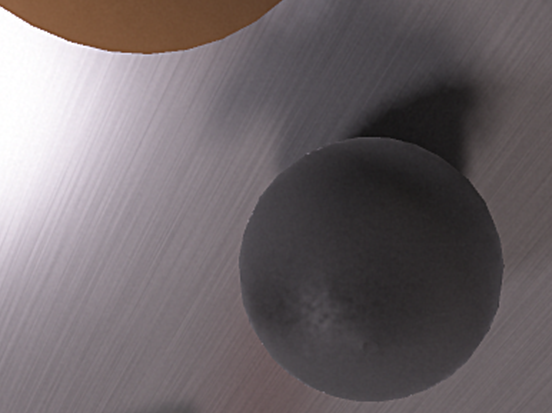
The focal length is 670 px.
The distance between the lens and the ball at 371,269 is 0.117 m.
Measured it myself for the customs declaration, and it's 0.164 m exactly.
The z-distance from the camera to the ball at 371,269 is 0.164 m.
